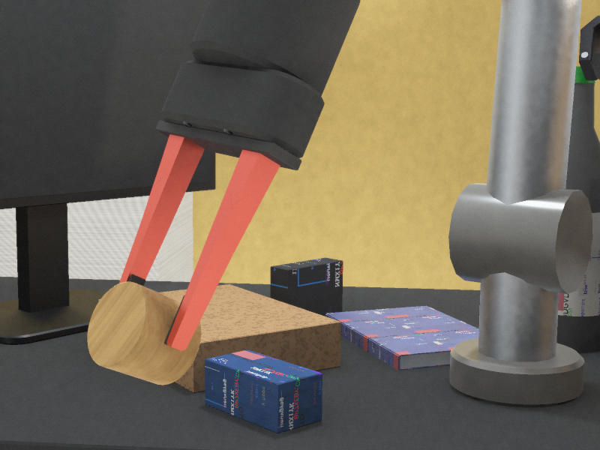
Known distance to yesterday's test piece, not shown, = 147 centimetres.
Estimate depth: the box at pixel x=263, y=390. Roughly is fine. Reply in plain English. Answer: Around 80 centimetres.
